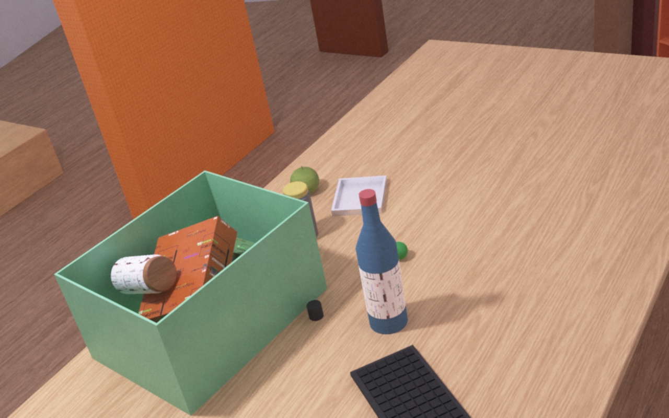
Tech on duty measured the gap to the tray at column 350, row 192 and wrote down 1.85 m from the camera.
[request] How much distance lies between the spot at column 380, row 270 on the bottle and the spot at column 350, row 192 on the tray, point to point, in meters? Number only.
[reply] 0.51
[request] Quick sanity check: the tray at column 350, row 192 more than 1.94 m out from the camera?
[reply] No
